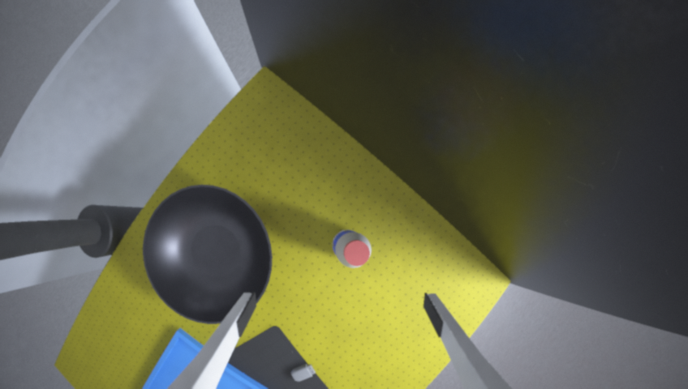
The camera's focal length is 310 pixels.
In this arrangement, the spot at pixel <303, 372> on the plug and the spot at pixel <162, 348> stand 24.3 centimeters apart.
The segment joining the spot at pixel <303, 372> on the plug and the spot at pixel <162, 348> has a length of 24.3 centimeters.
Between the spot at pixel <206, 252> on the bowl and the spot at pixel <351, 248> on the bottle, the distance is 23.4 centimeters.
